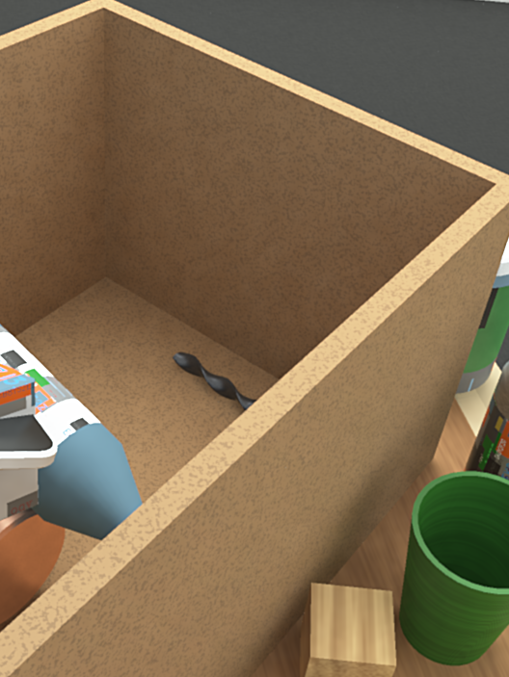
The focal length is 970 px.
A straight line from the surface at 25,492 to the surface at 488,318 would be 34.8 cm long.
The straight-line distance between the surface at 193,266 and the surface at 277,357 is 8.8 cm.
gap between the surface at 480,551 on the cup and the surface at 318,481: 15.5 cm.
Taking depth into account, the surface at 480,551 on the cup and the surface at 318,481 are 15.5 cm apart.
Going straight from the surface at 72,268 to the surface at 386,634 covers 35.9 cm.
